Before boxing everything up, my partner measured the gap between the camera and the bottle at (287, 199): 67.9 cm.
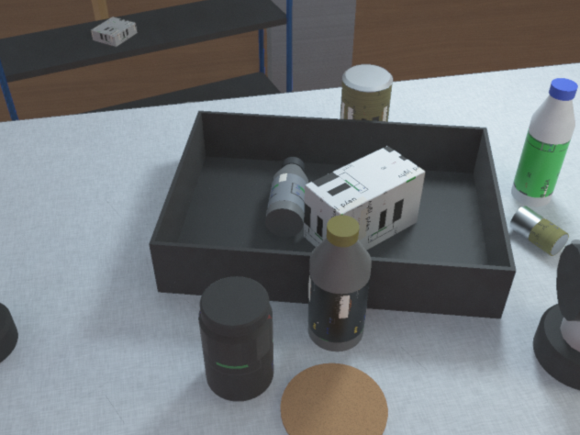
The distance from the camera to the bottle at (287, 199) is 67.9 cm.
